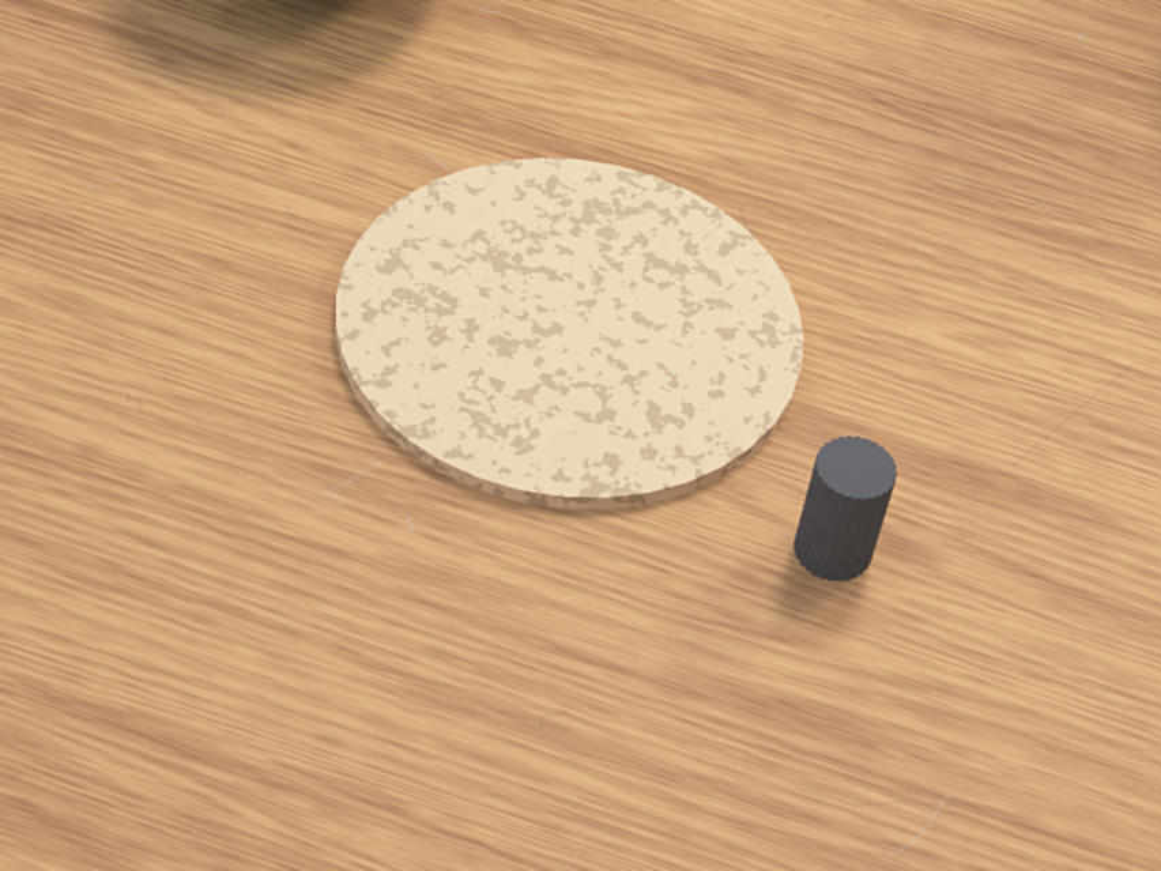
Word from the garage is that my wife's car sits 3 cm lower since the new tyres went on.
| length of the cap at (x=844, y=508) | 3 cm. |
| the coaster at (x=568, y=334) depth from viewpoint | 53 cm. |
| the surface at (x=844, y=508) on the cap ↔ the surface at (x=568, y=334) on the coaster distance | 8 cm. |
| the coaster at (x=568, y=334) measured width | 10 cm. |
